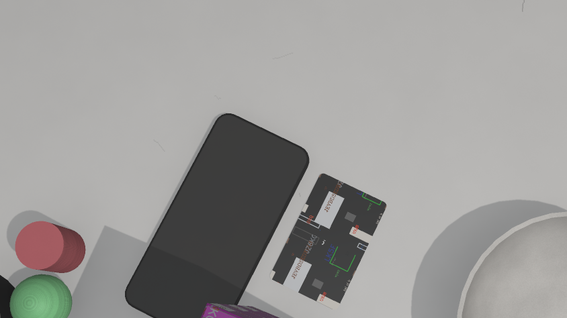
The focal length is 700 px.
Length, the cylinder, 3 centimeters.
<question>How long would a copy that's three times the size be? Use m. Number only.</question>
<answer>0.09</answer>
